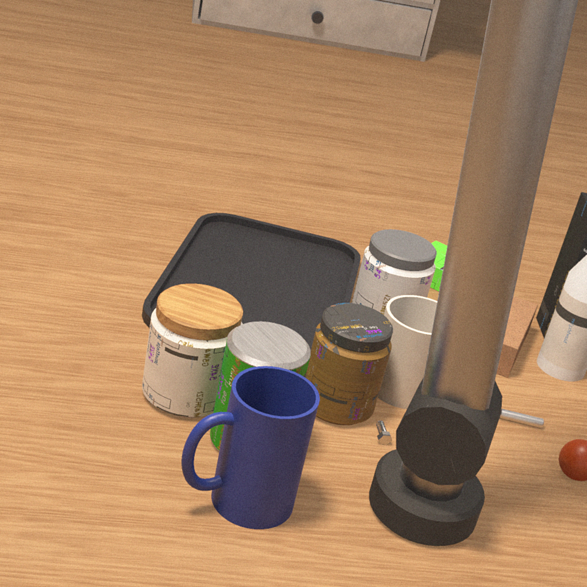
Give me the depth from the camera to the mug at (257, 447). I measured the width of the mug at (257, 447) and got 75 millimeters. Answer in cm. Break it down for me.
True size = 7.5 cm (given)
Edge pixels: (192, 430), (305, 458)
Apparent size = √((305 - 192)² + (458 - 430)²) = 116 px
Focal length ≈ 970 px
Depth = focal length · true size / apparent size = 970 · 7.5 / 116 = 62.7 cm
